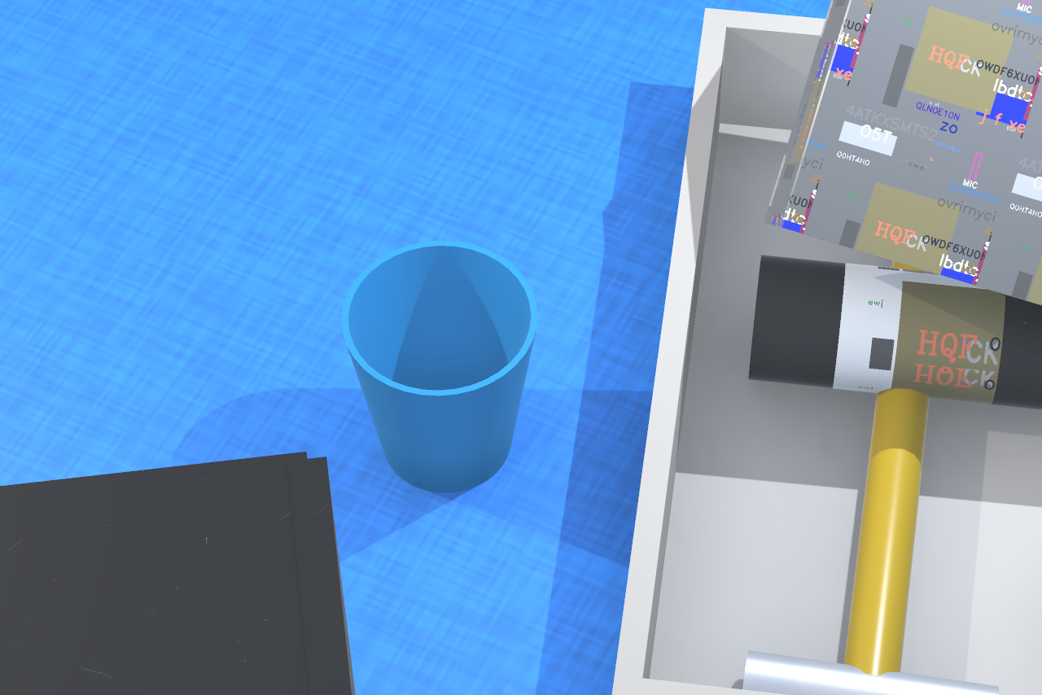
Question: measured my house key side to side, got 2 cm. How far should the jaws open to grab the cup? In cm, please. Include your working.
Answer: Distance from the camera ≈ 123.1 cm
Endpoints: (363, 393), (534, 334)
Size in the image = √((534 - 363)² + (393 - 334)²) = 181 px
Focal length ≈ 2740 px
Physical size = distance from the camera · size in the image / focal length = 123.1 · 181 / 2740 = 8.1 cm
